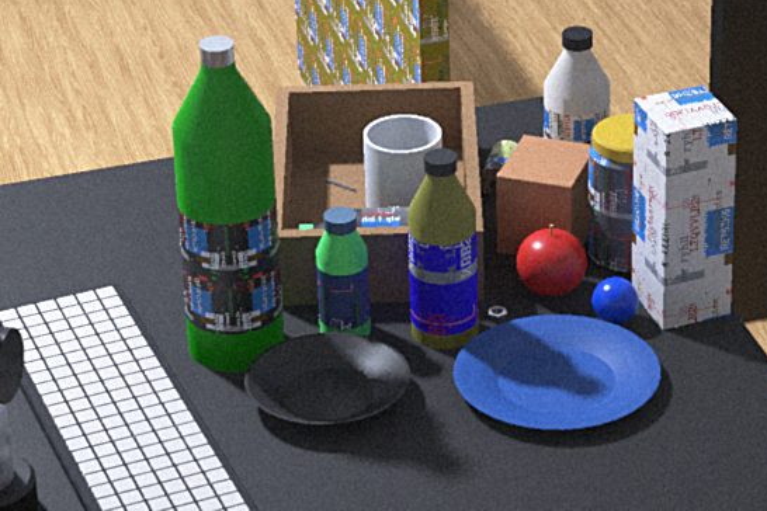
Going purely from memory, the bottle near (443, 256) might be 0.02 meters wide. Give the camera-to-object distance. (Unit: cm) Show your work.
True size ≈ 6.0 cm
Opposite edges: (408, 250), (474, 248)
Size in the image = √((474 - 408)² + (250 - 248)²) = 66 px
Focal length ≈ 2850 px
Depth = focal length · true size / size in the image = 2850 · 6.0 / 66 = 259.1 cm
